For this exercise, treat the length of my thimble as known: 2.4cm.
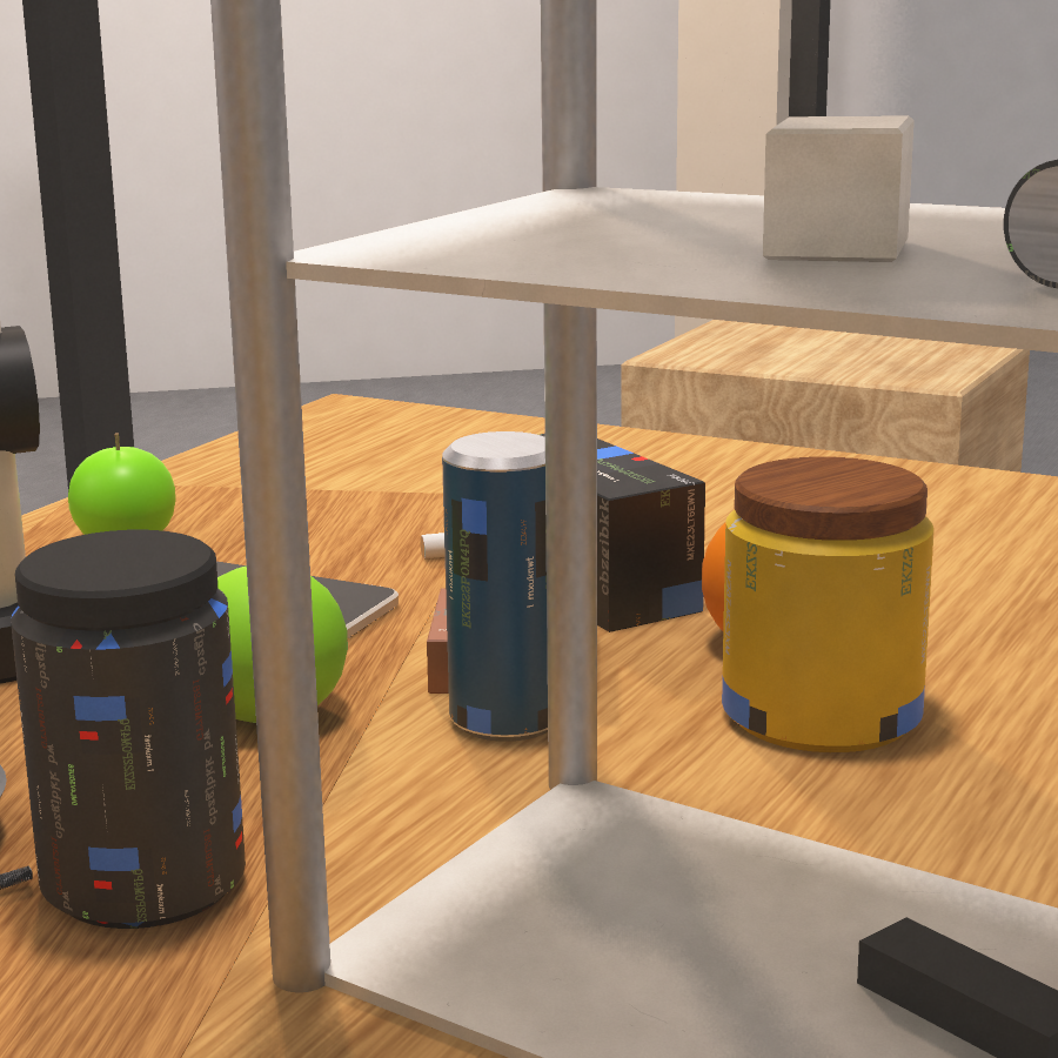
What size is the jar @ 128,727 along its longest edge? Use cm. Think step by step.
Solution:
Distance from the camera ≈ 68.4 cm
Endpoints: (111, 532), (150, 926)
Size in pixels = √((150 - 111)² + (926 - 532)²) = 396 px
Focal length ≈ 1820 px
True size = distance from the camera · size in pixels / focal length = 68.4 · 396 / 1820 = 14.9 cm
